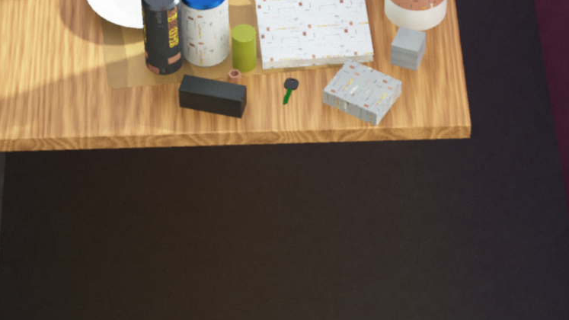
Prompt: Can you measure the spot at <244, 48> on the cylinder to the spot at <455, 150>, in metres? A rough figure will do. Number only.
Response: 1

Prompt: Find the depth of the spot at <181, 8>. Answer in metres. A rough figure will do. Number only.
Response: 2.8

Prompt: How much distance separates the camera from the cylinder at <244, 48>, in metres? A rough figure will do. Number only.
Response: 2.8

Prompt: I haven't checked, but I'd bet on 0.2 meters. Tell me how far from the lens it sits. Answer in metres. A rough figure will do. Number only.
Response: 2.8

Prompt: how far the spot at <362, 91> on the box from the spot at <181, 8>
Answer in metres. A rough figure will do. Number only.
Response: 0.3

